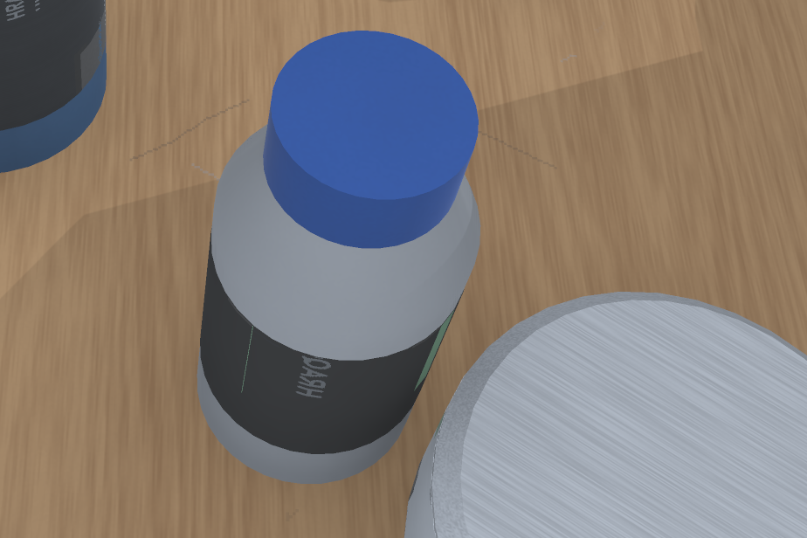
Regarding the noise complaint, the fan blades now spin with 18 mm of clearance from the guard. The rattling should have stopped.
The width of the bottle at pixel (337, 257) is 41 mm.
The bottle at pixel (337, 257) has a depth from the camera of 197 mm.
